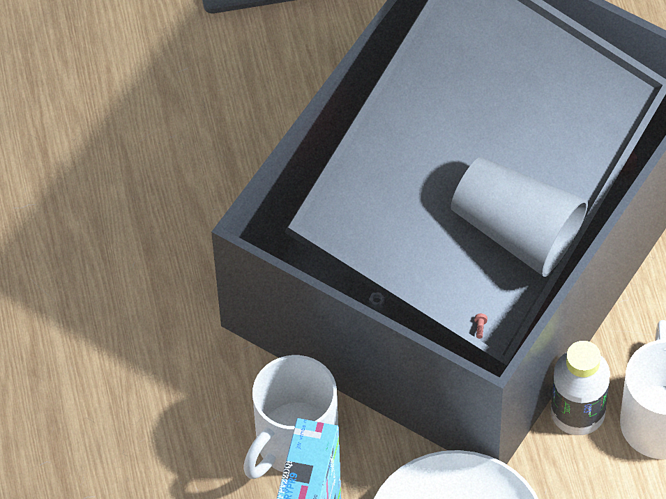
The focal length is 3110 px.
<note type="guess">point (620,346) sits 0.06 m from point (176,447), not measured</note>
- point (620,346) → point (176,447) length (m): 0.42
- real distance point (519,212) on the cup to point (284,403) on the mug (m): 0.29
